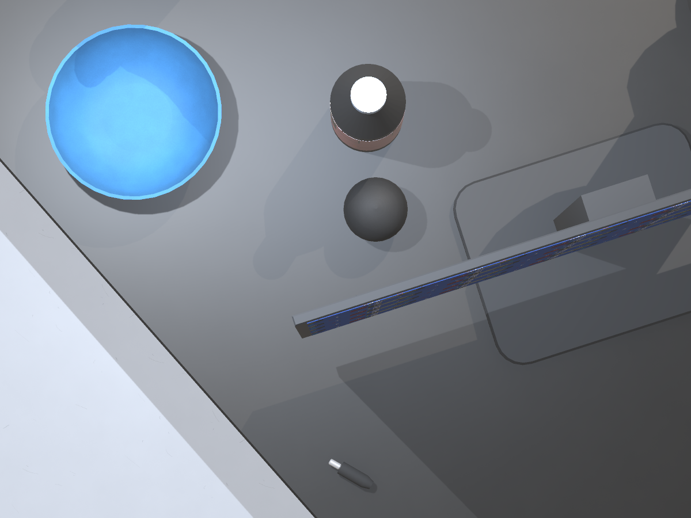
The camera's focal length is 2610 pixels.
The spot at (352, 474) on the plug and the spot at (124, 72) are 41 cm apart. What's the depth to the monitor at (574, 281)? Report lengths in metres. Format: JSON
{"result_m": 2.3}
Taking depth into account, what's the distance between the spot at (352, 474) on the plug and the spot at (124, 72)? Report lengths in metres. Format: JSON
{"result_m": 0.41}
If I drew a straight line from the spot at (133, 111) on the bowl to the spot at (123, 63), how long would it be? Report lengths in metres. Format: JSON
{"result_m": 0.04}
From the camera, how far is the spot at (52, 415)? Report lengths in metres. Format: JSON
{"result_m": 2.95}
